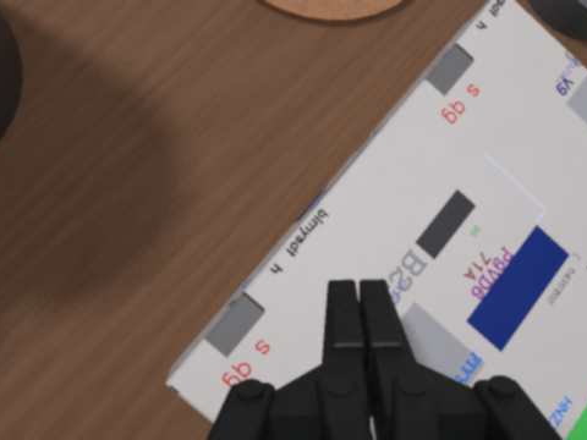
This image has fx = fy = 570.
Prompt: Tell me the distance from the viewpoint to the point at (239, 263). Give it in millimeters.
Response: approximately 192 mm

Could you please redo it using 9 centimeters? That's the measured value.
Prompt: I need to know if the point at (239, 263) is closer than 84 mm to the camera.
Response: no

